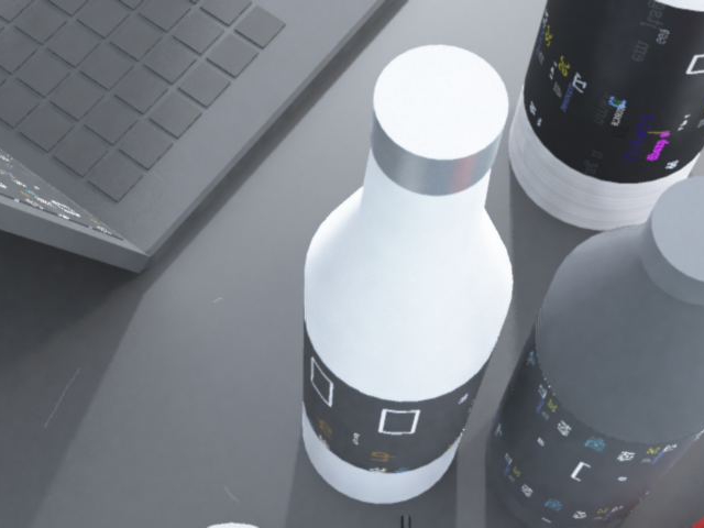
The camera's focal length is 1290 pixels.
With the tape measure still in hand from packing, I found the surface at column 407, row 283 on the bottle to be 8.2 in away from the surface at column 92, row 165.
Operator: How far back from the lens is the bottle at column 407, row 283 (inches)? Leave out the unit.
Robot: 11.9
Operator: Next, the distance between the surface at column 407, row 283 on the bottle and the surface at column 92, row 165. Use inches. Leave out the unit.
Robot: 8.2
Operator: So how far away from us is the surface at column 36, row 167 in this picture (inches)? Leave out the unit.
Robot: 18.7
